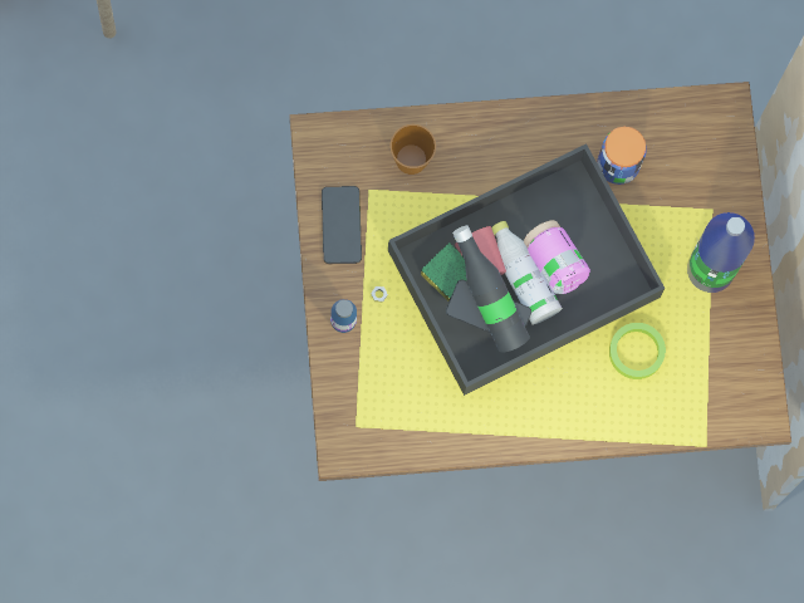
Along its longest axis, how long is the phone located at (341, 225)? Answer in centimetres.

14 cm.

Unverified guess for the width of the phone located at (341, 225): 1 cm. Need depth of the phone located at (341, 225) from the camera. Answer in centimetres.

526 cm.

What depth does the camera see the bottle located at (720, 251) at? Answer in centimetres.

503 cm.

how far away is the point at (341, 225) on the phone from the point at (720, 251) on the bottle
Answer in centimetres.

70 cm.

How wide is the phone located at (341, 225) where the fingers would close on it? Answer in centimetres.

7 cm.

